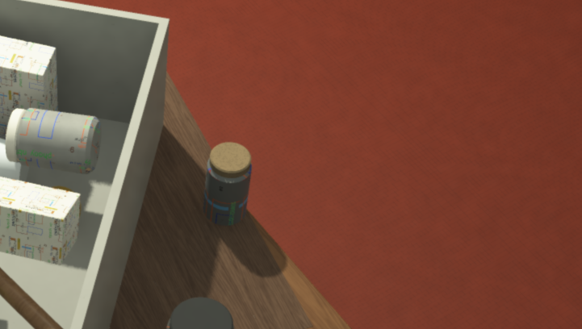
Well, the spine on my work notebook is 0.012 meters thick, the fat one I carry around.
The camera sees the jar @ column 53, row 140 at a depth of 1.78 meters.
